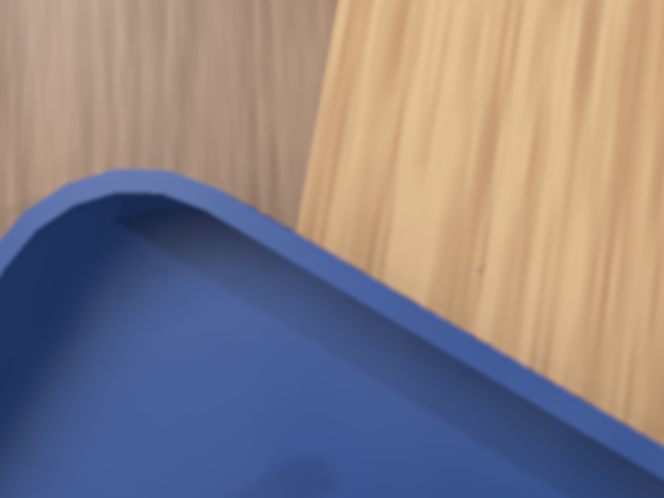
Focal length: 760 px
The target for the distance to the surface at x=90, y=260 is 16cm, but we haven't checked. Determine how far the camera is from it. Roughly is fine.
21cm.
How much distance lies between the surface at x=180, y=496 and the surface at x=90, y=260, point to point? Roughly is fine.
7cm.
